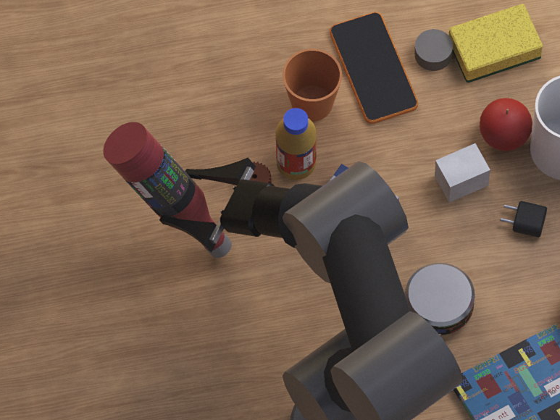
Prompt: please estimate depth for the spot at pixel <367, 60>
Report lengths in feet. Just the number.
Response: 15

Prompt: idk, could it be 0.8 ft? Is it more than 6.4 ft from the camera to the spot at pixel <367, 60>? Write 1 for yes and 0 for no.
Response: 1

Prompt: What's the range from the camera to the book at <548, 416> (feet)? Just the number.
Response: 14.3

